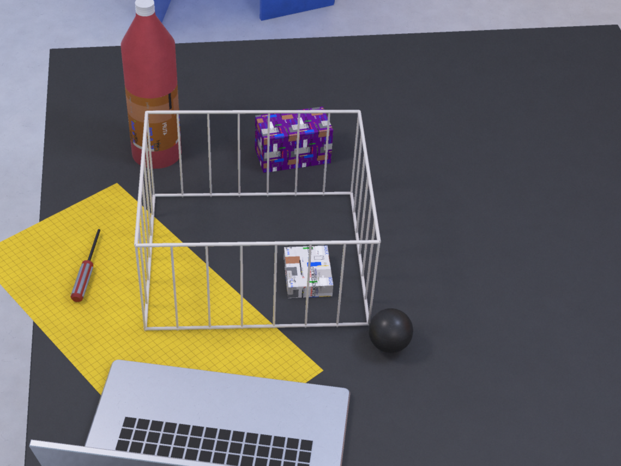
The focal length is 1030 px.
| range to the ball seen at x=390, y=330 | 151 centimetres |
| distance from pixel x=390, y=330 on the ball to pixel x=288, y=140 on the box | 44 centimetres |
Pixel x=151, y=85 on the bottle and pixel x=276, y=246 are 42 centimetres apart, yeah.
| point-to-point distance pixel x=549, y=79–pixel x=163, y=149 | 80 centimetres |
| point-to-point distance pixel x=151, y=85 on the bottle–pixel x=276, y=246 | 42 centimetres |
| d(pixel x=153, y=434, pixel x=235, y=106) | 76 centimetres |
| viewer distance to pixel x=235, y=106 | 197 centimetres |
